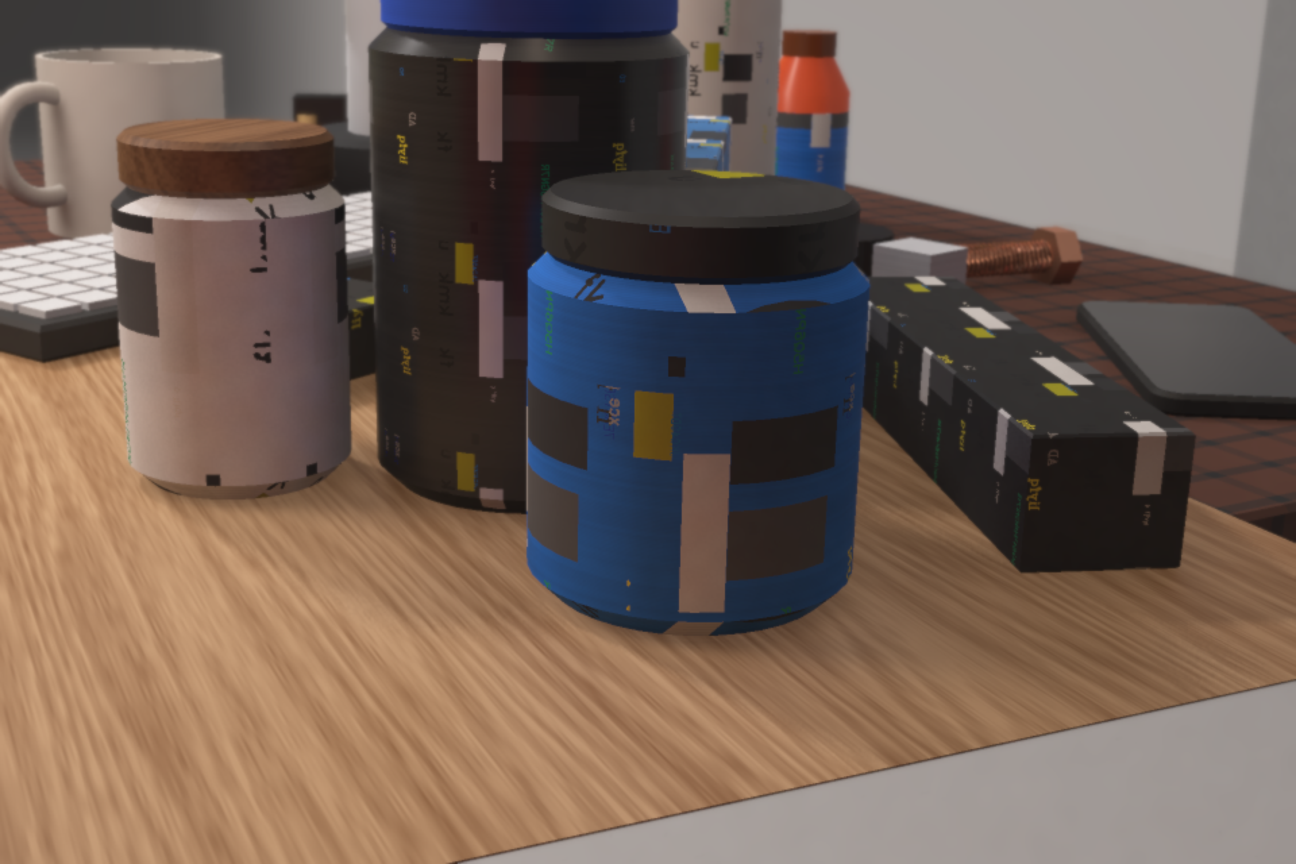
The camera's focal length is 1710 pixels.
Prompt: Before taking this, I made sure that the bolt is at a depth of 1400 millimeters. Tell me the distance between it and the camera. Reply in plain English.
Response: The bolt has a depth from the camera of 1400 millimeters.

